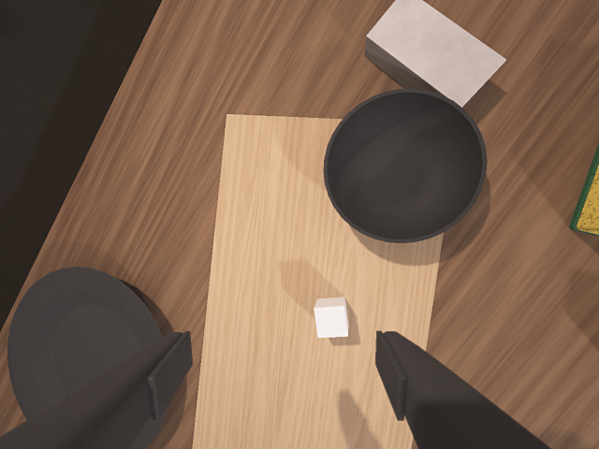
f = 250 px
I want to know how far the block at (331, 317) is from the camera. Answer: About 22 centimeters
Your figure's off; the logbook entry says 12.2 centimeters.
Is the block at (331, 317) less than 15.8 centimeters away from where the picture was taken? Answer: Yes
